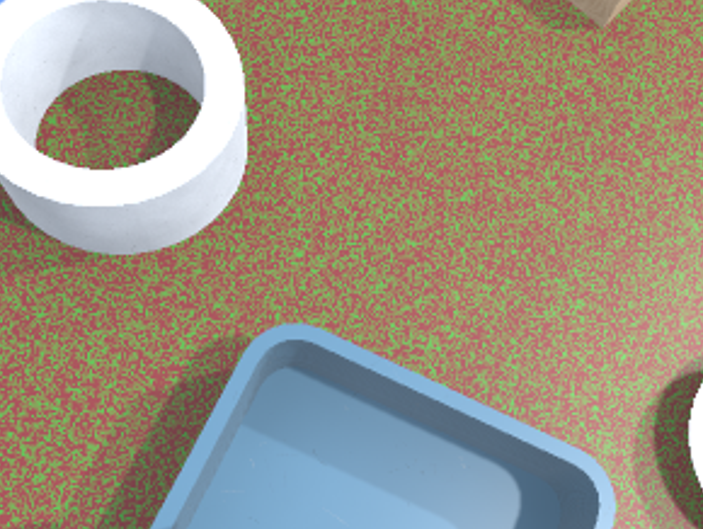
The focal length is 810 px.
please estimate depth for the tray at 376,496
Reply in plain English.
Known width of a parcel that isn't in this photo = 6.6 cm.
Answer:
The camera is separated from the tray at 376,496 by 32.2 cm.
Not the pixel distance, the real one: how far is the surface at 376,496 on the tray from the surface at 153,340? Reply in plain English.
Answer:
Measured point to point, the surface at 376,496 on the tray and the surface at 153,340 are 11.2 cm apart.
